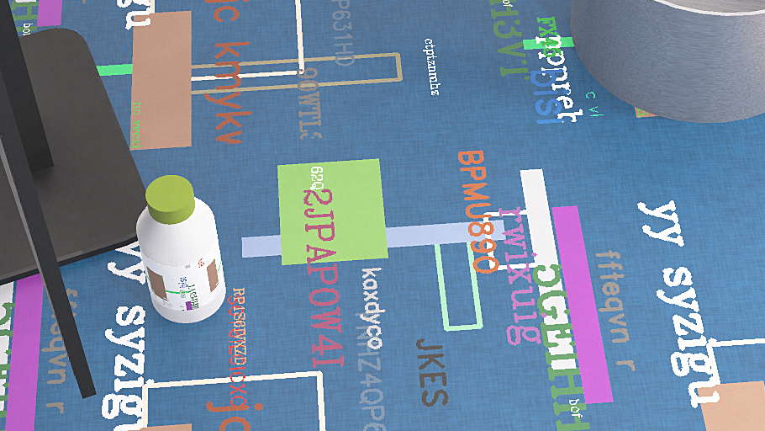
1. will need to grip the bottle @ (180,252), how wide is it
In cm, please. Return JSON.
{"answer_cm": 5}
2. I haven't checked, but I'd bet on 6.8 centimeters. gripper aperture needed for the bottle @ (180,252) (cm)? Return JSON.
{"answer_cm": 5}
